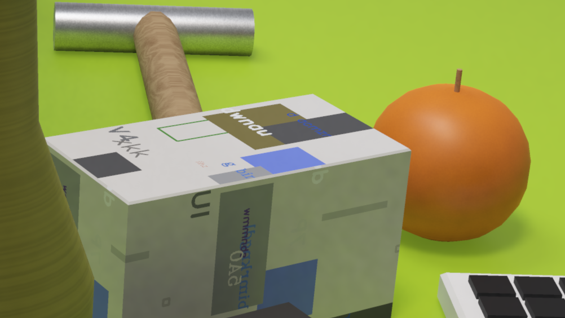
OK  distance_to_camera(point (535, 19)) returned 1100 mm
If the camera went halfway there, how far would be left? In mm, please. 550 mm
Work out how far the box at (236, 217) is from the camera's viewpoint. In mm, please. approximately 631 mm
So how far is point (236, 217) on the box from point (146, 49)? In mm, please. approximately 302 mm
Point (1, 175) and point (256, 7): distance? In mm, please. approximately 707 mm
